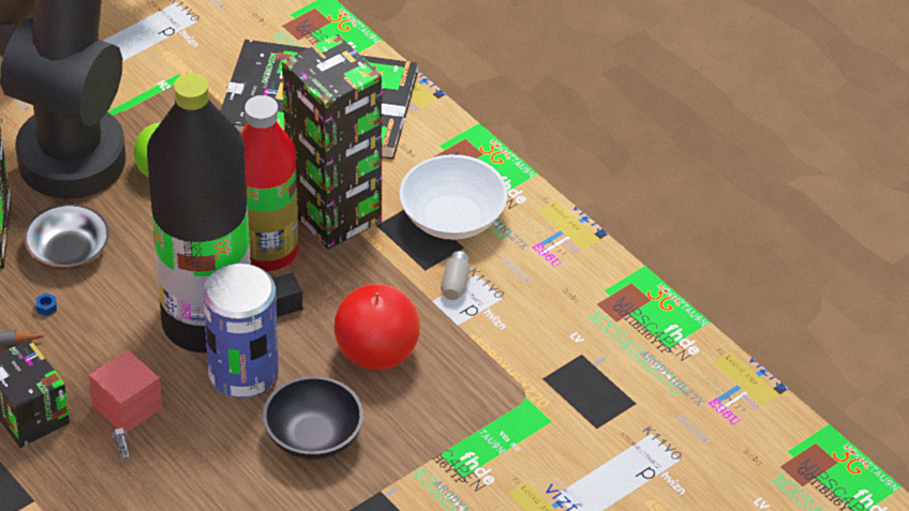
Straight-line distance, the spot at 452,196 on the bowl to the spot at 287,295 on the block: 0.22 m.
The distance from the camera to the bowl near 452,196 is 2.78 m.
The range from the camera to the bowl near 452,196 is 2.78 m.
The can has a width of 0.06 m.
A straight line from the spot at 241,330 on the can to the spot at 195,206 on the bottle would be 0.12 m long.
